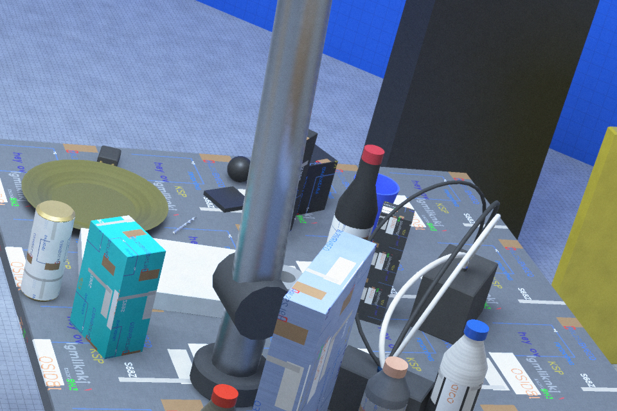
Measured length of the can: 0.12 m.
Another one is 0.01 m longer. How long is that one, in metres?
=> 0.13
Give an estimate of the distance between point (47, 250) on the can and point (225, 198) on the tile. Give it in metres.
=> 0.41
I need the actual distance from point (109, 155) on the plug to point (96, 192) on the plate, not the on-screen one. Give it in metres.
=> 0.09
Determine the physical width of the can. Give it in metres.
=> 0.04
